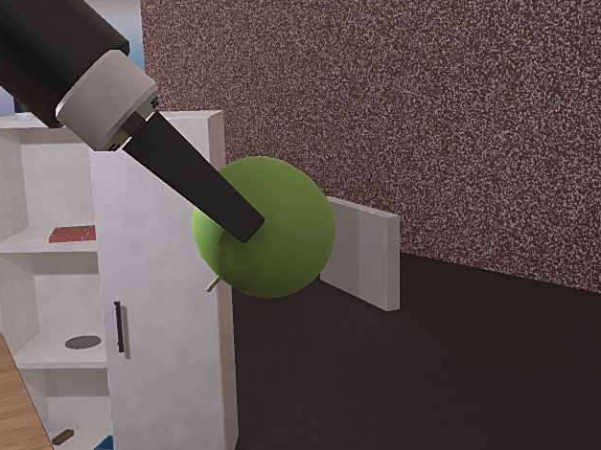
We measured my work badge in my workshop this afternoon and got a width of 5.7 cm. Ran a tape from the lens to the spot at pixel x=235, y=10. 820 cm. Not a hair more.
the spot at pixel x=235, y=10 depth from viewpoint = 820 cm
